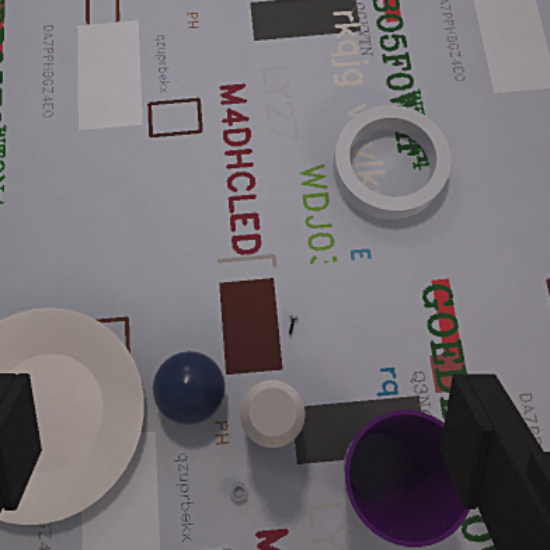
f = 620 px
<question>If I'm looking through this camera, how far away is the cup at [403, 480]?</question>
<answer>Estimated at 50 cm.</answer>
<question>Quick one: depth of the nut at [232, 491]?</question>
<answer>Looks like 49 cm.</answer>
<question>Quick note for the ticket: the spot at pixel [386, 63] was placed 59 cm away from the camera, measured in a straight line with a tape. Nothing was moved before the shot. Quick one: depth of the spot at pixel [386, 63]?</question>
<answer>59 cm, going by the figure you gave.</answer>
